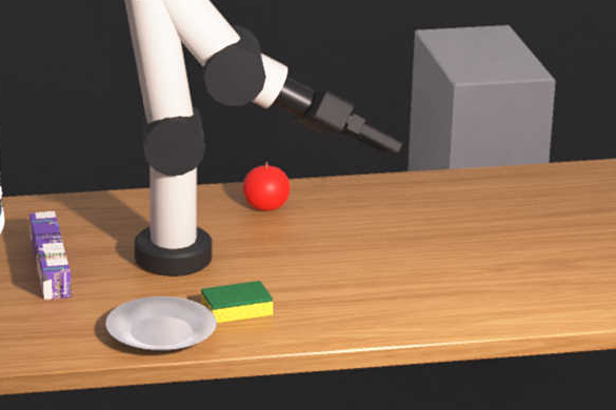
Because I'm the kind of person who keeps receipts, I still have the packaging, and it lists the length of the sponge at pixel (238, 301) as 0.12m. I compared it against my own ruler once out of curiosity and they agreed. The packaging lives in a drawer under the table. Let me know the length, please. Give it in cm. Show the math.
True size ~ 12.0 cm (your figure)
So the length is 12.0 cm.
